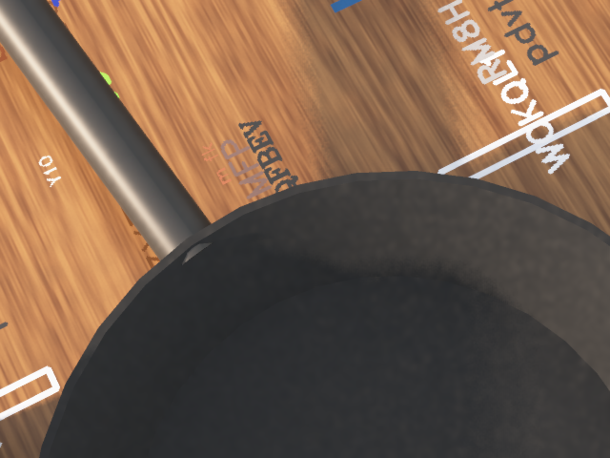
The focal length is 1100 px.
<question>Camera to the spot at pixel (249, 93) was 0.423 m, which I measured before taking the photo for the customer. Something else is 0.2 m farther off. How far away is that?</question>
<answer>0.623 m.</answer>
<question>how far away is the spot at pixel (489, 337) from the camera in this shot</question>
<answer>0.392 m.</answer>
